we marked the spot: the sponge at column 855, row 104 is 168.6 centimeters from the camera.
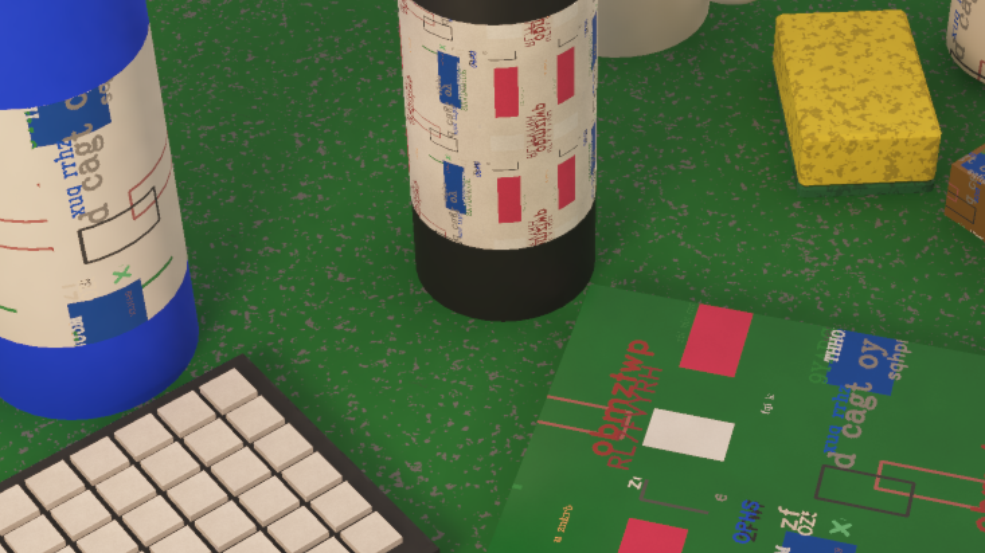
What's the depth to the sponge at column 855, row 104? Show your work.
Depth ≈ 168.6 cm (as stated)
Answer: 168.6 cm
